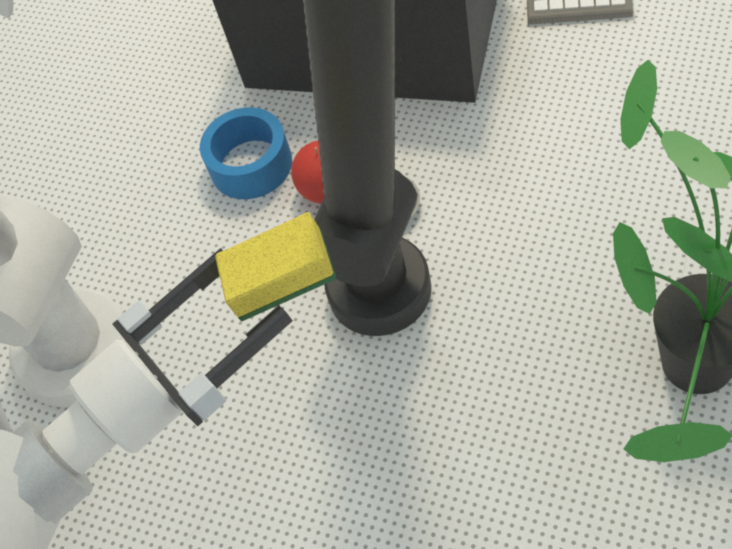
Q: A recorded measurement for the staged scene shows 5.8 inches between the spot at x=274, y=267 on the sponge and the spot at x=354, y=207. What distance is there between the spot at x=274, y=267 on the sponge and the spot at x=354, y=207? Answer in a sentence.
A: A straight line from the spot at x=274, y=267 on the sponge to the spot at x=354, y=207 would be 5.8 inches long.
